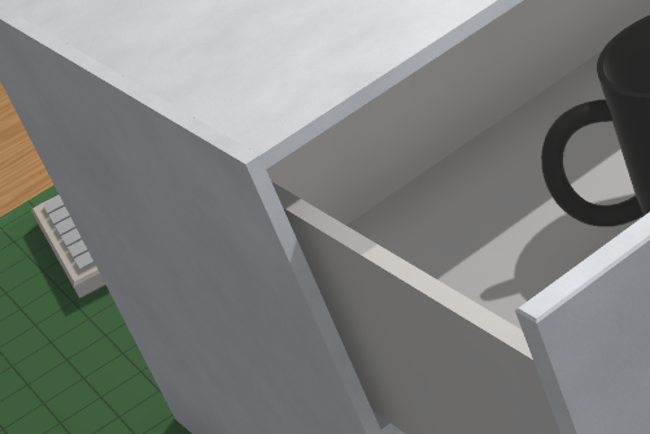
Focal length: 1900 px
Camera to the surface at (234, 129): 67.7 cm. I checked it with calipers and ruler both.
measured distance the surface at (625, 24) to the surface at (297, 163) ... 18.3 cm.
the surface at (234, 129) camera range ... 67.7 cm.
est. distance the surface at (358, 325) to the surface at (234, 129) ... 8.4 cm.
